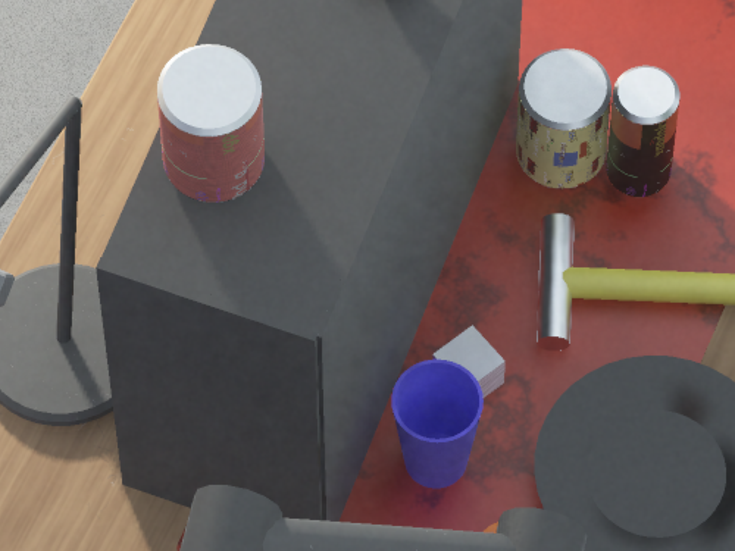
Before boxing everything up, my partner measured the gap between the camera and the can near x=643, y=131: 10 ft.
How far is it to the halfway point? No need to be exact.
5 ft

